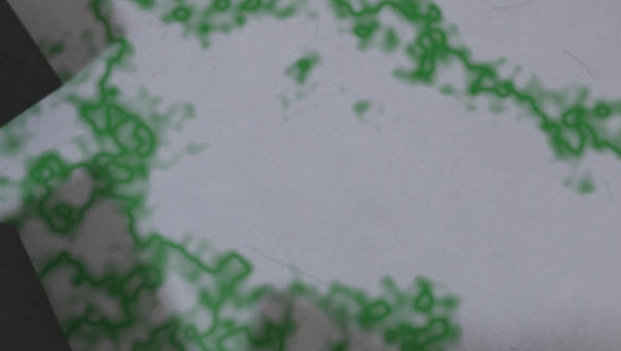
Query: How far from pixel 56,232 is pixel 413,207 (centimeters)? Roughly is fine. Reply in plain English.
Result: The vector from pixel 413,207 to pixel 56,232 has a length of 9 cm.
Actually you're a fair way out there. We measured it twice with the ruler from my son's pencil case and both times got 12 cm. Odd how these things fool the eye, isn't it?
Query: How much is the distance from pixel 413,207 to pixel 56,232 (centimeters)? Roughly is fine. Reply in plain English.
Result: A string stretched from pixel 413,207 to pixel 56,232 would measure 12 cm.
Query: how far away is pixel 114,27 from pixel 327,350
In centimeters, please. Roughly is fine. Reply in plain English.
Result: The segment joining pixel 327,350 and pixel 114,27 has a length of 13 cm.
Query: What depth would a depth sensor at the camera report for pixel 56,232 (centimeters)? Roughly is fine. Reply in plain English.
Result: The depth of pixel 56,232 is 23 cm.
